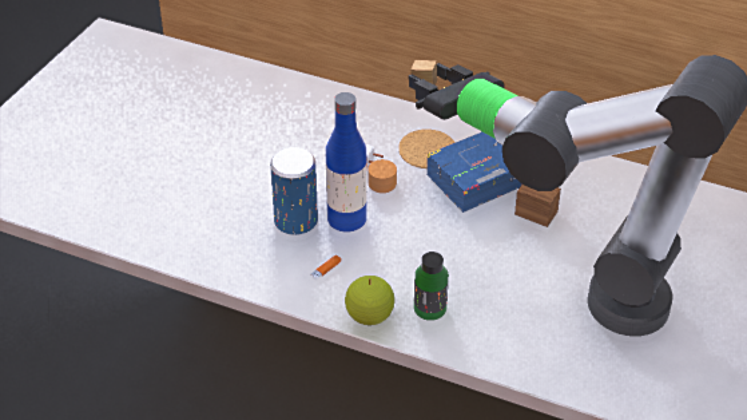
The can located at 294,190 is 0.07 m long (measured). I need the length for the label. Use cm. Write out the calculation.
Actual span ~ 7.0 cm (as stated)
So the length is 7.0 cm.
